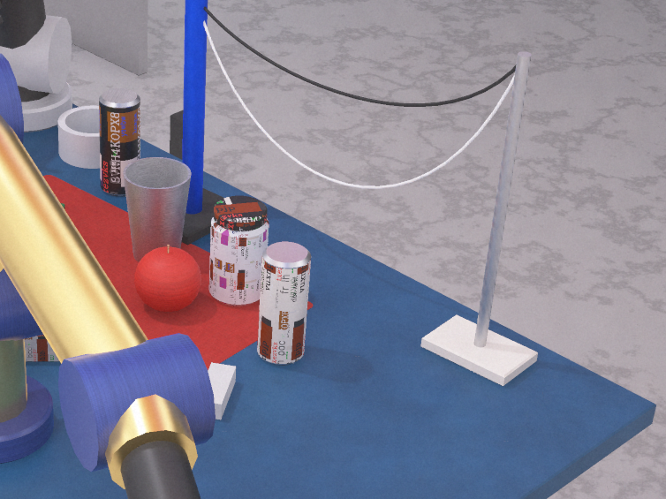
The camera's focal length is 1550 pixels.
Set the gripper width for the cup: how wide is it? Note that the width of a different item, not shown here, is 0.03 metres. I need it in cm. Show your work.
Depth ≈ 186.2 cm
Edges: (128, 211), (186, 204)
Size in pixels = √((186 - 128)² + (211 - 204)²) = 58 px
Actual size = depth · size in pixels / focal length = 186.2 · 58 / 1550 = 7.0 cm
